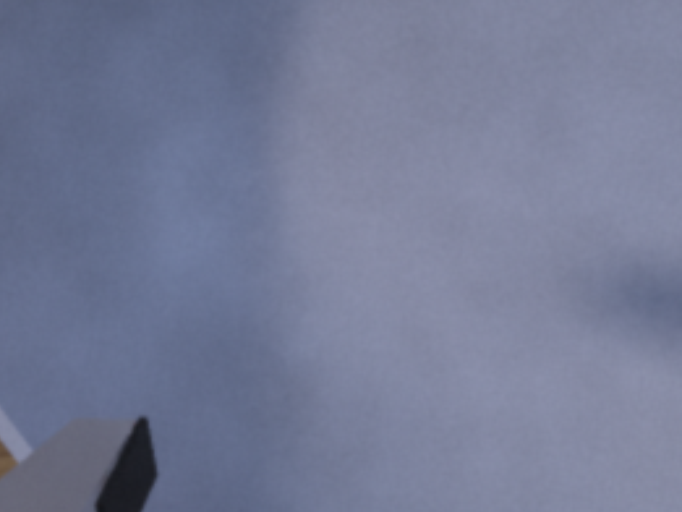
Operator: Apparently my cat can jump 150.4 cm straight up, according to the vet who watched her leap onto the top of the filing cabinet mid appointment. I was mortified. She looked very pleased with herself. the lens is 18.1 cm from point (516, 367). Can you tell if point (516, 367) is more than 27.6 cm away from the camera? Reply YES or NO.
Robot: NO
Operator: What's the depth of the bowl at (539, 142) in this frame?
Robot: about 16.1 cm
